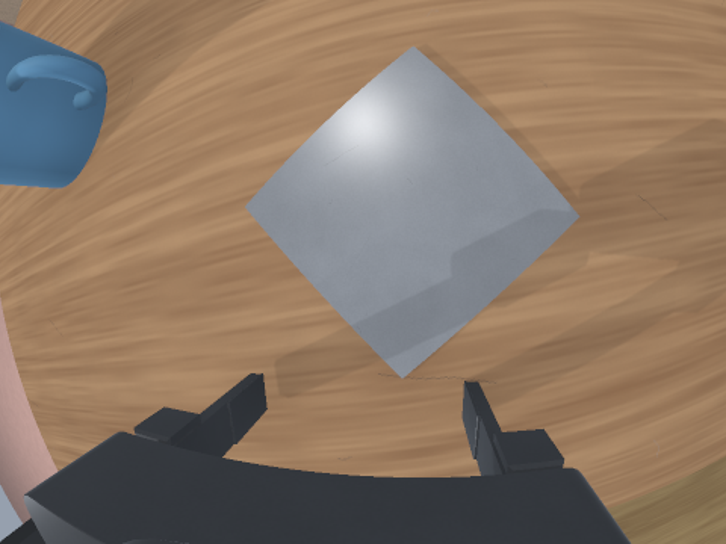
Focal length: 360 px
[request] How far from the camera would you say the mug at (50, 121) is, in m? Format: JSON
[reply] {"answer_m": 0.124}
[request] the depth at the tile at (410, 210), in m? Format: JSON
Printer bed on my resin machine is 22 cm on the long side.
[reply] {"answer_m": 0.13}
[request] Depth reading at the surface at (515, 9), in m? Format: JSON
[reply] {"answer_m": 0.115}
